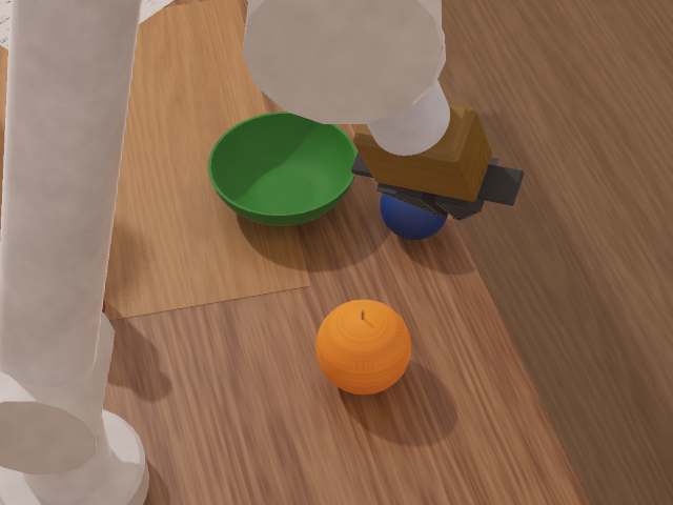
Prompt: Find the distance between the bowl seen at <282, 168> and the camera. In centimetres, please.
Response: 144.8 cm

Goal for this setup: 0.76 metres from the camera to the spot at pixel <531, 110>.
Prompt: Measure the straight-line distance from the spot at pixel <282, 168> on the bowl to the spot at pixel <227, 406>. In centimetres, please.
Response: 29.6 cm

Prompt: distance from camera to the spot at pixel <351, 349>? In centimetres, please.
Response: 120.7 cm

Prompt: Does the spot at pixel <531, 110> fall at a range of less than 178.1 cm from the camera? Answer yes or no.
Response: No

